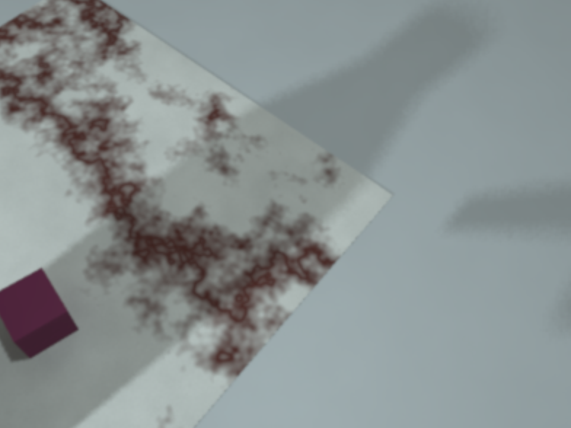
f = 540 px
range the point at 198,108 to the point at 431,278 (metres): 0.15
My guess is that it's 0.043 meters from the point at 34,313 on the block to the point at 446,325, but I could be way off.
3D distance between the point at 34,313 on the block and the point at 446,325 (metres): 0.179
